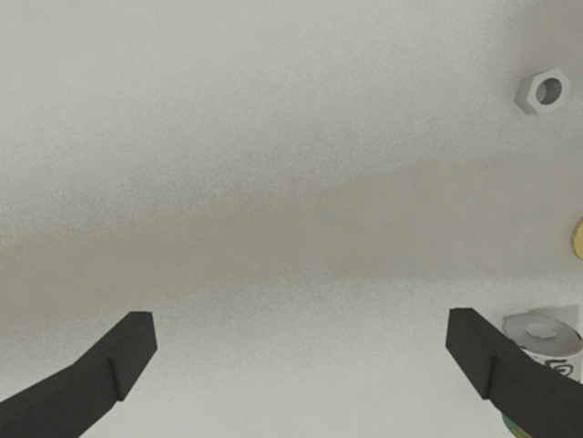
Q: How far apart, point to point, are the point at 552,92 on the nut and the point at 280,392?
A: 16.7 centimeters
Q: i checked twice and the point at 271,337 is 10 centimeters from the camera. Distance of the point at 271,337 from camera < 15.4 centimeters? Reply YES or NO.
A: YES
